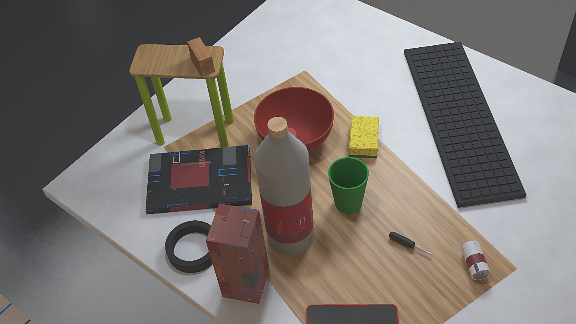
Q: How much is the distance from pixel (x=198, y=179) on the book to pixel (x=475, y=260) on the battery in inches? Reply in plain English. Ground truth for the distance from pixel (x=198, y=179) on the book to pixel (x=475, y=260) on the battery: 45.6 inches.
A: Straight-line distance, pixel (x=198, y=179) on the book to pixel (x=475, y=260) on the battery: 45.6 inches.
